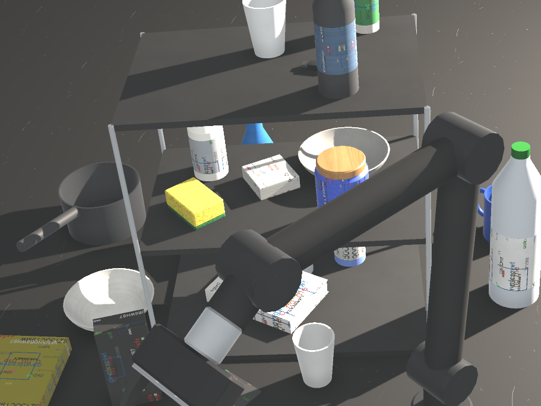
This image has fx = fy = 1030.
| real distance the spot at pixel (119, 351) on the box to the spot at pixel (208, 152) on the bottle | 0.37m. |
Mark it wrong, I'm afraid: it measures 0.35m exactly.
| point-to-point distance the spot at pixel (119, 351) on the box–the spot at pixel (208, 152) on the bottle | 0.35m. |
